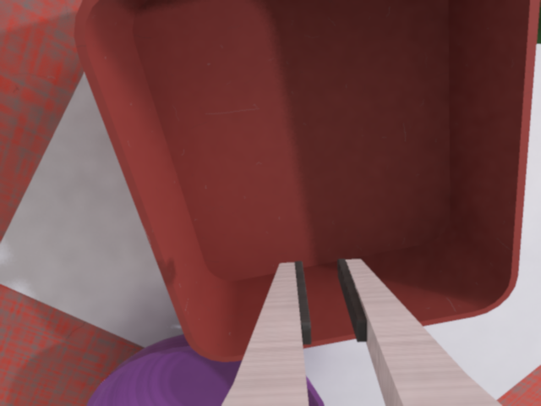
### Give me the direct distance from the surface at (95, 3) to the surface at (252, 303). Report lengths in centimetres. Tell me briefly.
I get 14.9 cm.

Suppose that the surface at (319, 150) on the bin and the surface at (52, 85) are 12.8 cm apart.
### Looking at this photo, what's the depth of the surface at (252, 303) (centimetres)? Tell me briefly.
21.1 cm.

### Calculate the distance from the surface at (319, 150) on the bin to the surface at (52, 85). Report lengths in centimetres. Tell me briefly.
From what you told me, 12.8 cm.

